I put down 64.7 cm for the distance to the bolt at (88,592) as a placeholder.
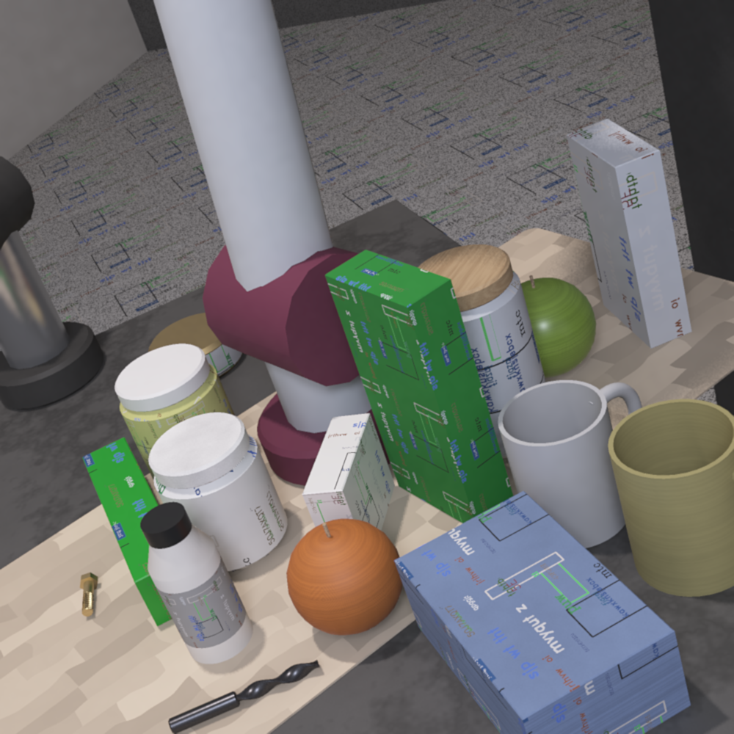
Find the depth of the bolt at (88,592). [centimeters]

Around 89.6 cm.

